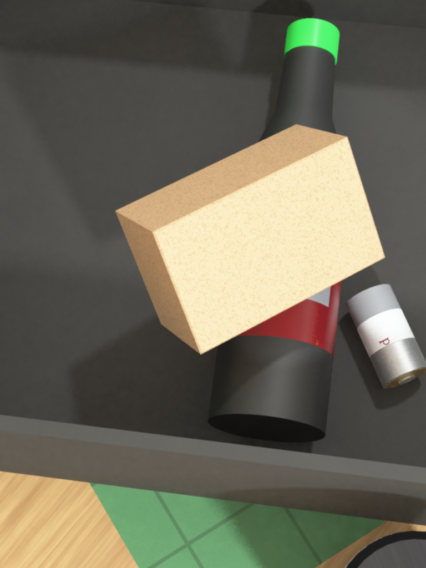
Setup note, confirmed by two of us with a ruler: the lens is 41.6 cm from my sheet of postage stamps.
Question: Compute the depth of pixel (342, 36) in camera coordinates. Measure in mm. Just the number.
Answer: 687

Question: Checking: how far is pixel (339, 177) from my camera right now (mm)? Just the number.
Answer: 523

